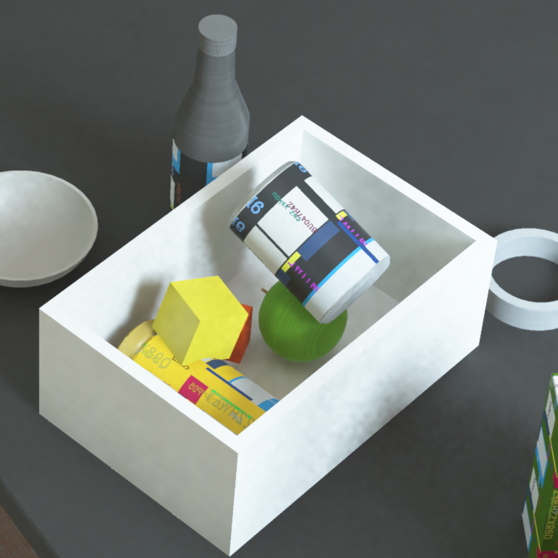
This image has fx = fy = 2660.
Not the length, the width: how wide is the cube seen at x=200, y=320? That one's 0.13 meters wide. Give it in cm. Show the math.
Actual span = 13.0 cm (your figure)
No estimate is needed, so the answer is 13.0 cm.
